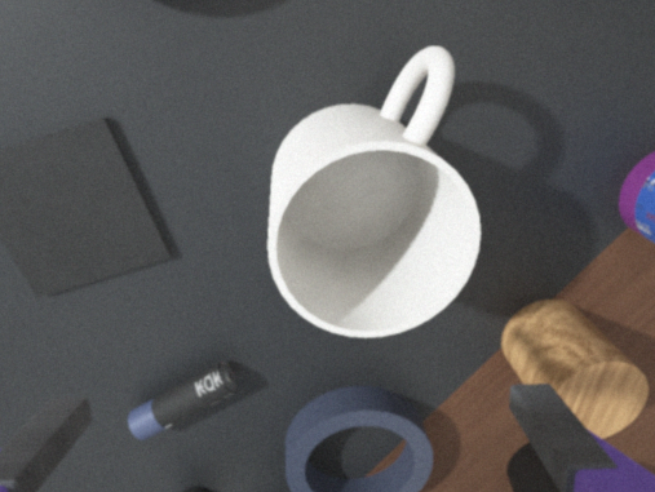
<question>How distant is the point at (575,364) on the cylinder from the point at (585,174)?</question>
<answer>109 millimetres</answer>
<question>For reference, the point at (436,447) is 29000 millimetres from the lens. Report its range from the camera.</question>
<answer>It looks closer to 373 millimetres, so I'd double-check that 29000 millimetres.</answer>
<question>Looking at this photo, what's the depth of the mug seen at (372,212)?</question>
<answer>286 millimetres</answer>
